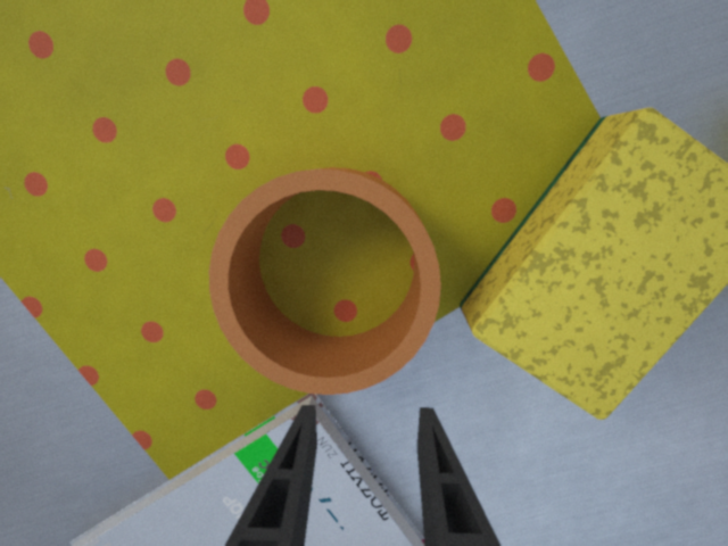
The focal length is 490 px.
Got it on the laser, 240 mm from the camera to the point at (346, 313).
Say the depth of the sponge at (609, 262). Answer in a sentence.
The camera is 188 mm from the sponge at (609, 262).

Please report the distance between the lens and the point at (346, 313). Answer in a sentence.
The depth is 240 mm.

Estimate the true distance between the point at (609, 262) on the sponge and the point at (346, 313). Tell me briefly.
118 mm

